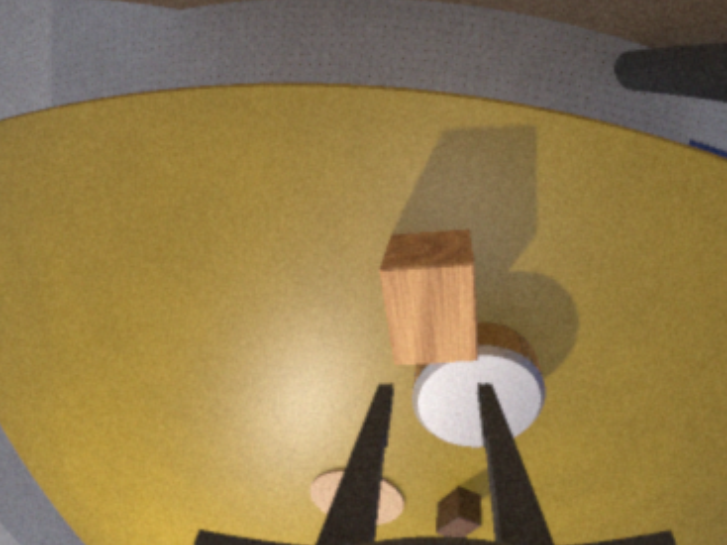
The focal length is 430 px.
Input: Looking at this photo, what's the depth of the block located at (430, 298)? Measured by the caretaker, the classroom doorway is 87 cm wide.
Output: 20.4 cm.
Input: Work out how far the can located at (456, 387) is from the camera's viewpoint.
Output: 24.4 cm.
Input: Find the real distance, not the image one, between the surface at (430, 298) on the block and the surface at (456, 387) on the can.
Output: 7.2 cm.
